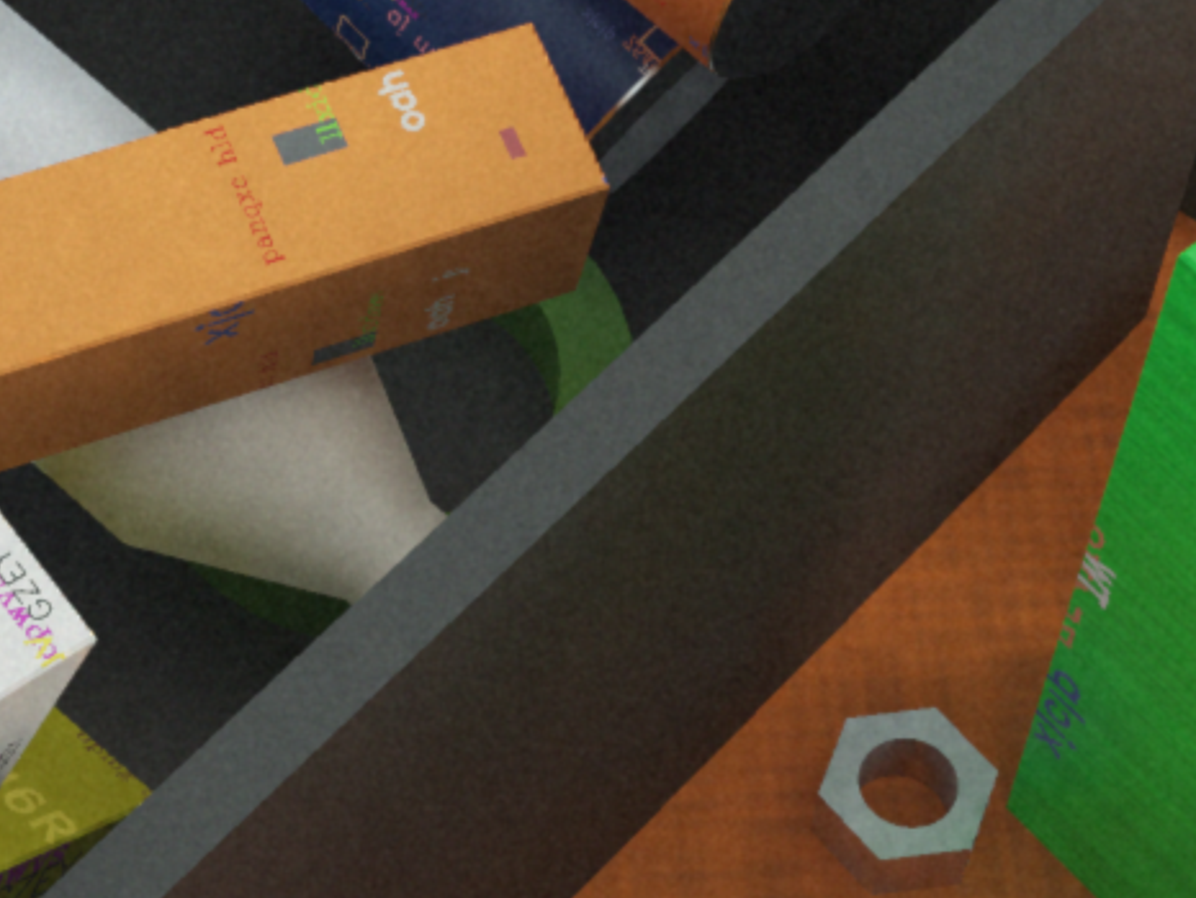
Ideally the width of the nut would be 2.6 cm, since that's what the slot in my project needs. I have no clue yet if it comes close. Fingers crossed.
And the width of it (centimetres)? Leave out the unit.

3.2

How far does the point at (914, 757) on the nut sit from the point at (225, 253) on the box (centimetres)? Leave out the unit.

19.3

